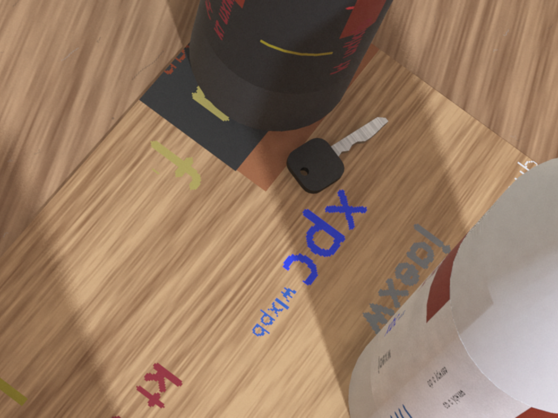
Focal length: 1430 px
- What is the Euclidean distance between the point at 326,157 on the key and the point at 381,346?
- That's roughly 113 mm.
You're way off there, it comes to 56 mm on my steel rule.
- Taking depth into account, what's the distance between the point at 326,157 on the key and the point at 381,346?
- I'll go with the given 56 mm.
